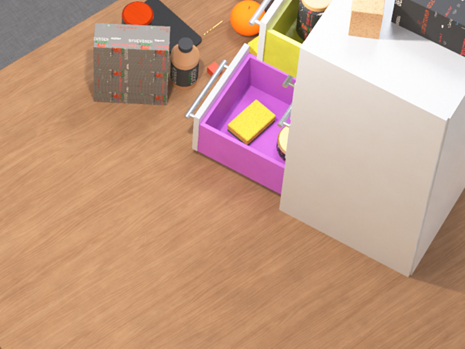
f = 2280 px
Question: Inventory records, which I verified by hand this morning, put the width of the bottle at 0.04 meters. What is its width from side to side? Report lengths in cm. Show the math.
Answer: Physical size = 4.0 cm (given)
No estimate is needed, so the answer is 4.0 cm.
